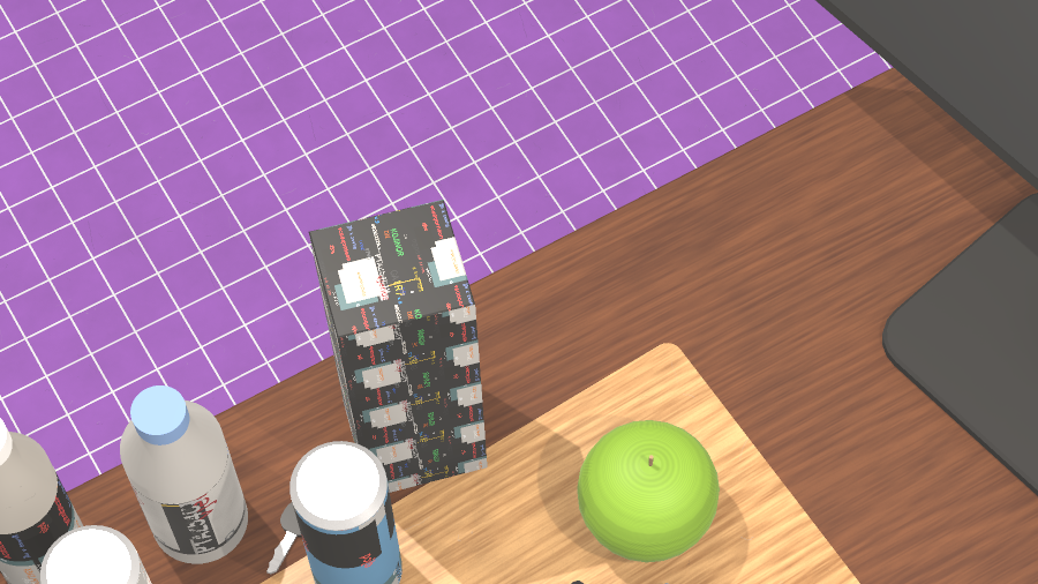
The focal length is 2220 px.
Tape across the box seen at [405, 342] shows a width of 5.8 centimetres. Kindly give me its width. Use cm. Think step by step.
Real size ≈ 5.8 cm (your figure)
So the width is 5.8 cm.
